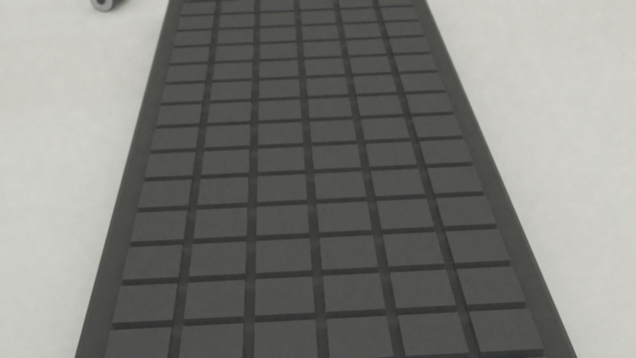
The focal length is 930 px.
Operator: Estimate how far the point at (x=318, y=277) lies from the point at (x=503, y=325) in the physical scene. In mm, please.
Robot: 55
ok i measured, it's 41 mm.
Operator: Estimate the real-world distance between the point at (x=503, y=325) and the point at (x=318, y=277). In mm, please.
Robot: 41
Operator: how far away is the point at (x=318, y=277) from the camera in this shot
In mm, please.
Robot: 198
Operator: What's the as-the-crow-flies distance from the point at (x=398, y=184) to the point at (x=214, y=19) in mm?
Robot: 132
